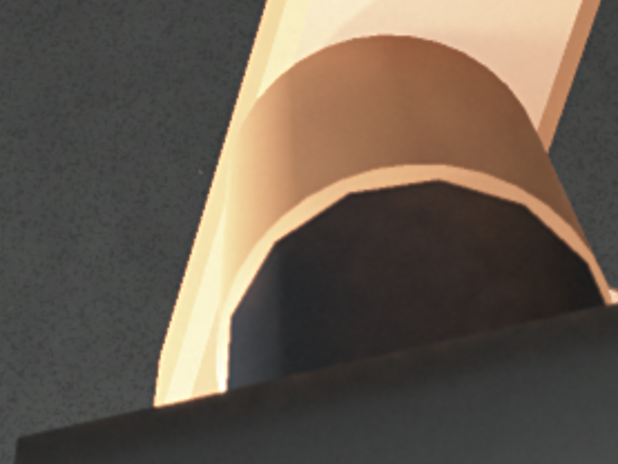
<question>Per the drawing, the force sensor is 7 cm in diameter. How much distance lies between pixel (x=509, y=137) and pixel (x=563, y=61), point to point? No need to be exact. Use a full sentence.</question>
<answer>In the real scene, pixel (x=509, y=137) and pixel (x=563, y=61) are separated by 4 cm, point to point.</answer>
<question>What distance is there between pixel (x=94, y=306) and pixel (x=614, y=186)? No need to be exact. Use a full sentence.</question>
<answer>Going straight from pixel (x=94, y=306) to pixel (x=614, y=186) covers 34 cm.</answer>
